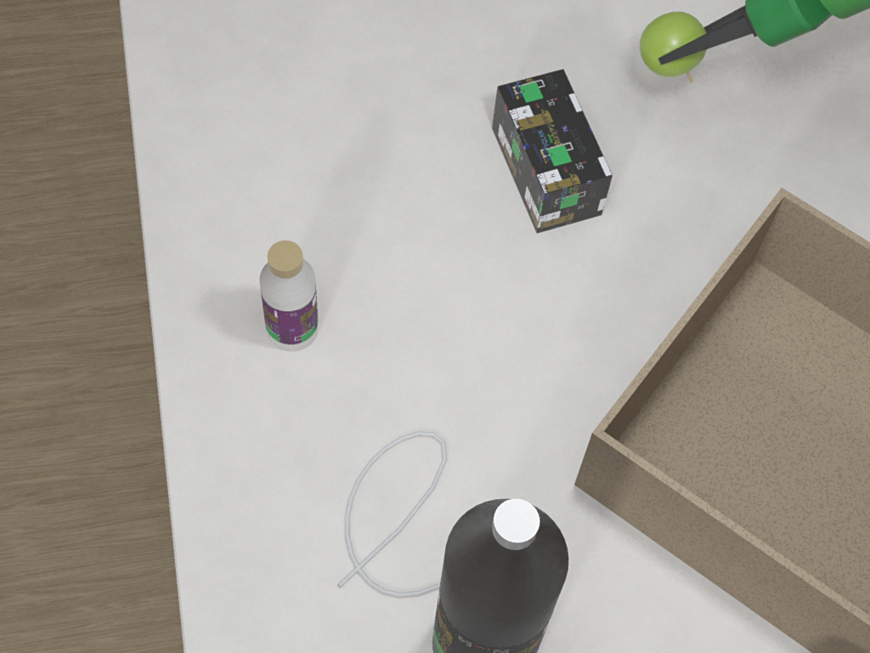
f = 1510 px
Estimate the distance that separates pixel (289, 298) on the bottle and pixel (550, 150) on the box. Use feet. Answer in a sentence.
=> A straight line from pixel (289, 298) on the bottle to pixel (550, 150) on the box would be 1 foot long.
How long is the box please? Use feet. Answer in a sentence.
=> The true length of the box, not its pixel size, is 0.5 feet.
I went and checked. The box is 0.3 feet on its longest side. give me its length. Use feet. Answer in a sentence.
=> The longest visible dimension of the box is 0.3 feet.
